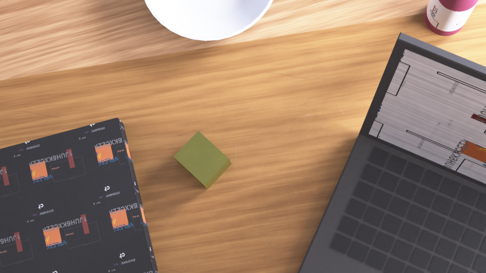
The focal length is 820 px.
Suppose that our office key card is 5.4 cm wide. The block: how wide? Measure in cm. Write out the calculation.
Distance from the camera ≈ 82.0 cm
Endpoints: (185, 143), (220, 176)
Apparent size = √((220 - 185)² + (176 - 143)²) = 48 px
Actual size = distance from the camera · apparent size / focal length = 82.0 · 48 / 820 = 4.8 cm
